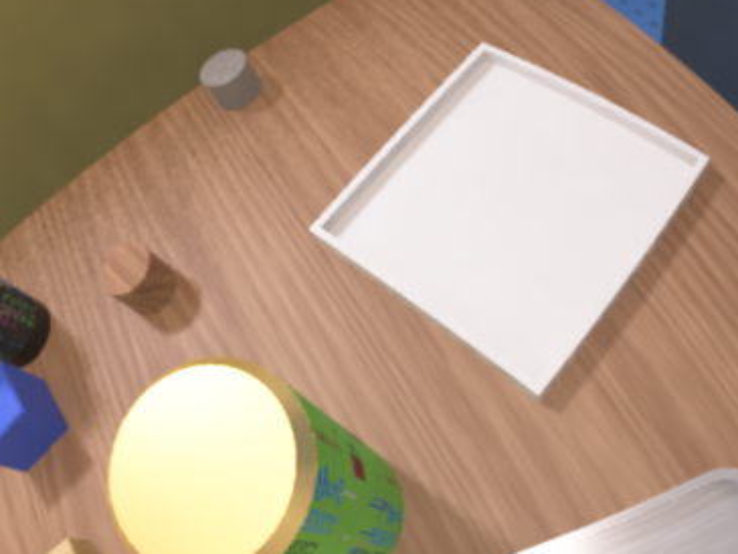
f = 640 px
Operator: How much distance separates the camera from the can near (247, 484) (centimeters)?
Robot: 15.6
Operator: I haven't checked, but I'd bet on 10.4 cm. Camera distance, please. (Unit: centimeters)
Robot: 15.6
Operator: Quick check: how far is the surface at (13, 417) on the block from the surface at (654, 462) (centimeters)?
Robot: 30.5
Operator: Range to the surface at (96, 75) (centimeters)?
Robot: 59.1
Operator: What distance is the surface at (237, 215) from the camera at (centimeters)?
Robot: 35.2
